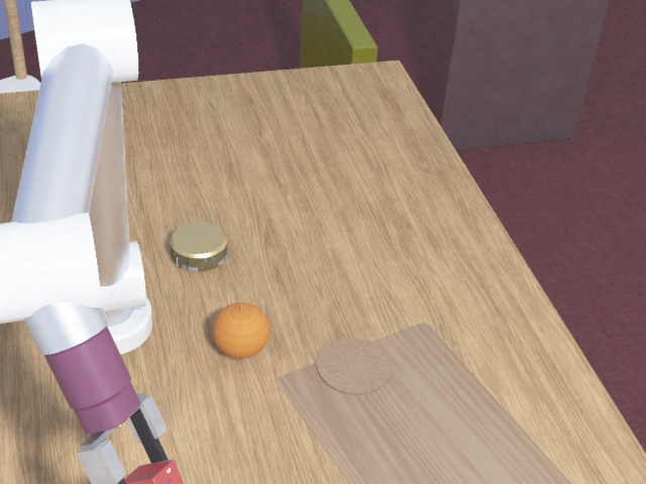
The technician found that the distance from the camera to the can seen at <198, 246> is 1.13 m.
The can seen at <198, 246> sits 1.13 m from the camera.
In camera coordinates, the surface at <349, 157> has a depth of 1.33 m.
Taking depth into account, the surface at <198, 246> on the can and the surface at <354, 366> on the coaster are 0.23 m apart.
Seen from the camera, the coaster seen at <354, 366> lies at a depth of 1.04 m.
